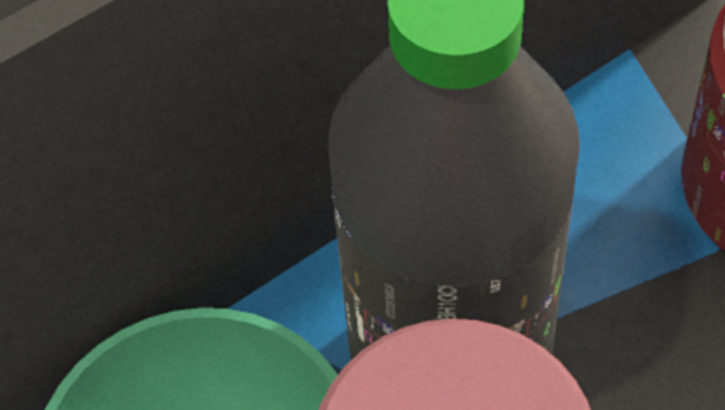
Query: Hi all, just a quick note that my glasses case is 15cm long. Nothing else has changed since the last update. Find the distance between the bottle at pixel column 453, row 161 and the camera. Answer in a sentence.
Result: The camera is 38cm from the bottle at pixel column 453, row 161.
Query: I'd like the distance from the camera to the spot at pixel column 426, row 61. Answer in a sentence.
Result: I'd say 35cm.
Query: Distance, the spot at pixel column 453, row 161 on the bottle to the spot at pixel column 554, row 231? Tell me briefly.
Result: Estimated: 4cm.
